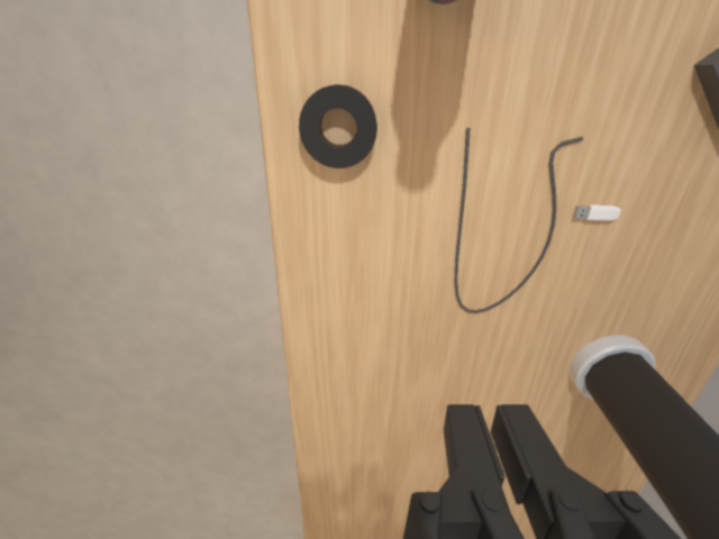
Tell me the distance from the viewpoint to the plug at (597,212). around 35.9 cm
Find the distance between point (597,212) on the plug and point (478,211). around 11.3 cm
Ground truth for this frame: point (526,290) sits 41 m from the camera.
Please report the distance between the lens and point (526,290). It looks closer to 41 cm, so I'd double-check that 41 m.
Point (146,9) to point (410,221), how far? around 85.9 cm
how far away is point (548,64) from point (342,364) around 37.6 cm
